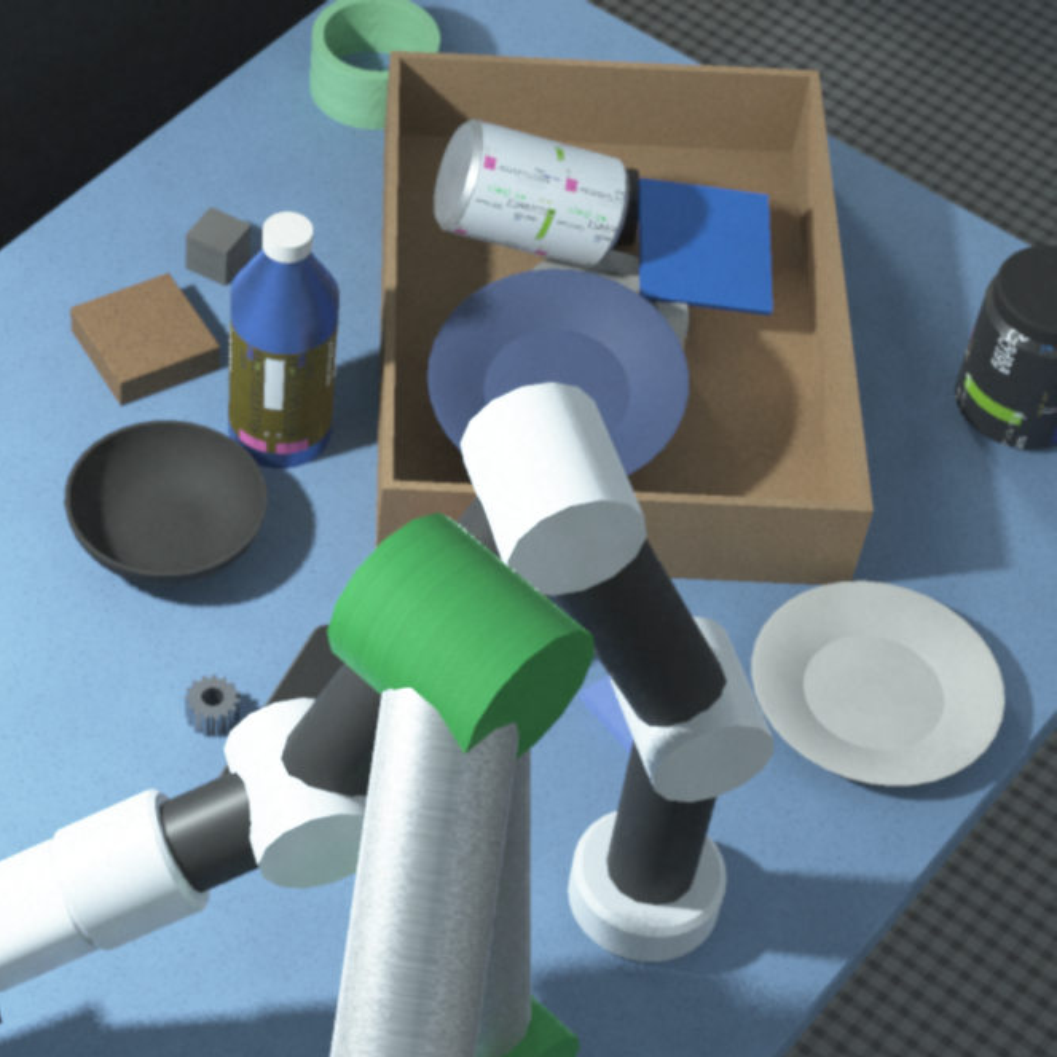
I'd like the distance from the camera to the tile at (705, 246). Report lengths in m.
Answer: Approx. 1.84m.
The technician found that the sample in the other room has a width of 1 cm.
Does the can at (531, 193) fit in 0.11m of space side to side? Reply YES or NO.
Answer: YES.
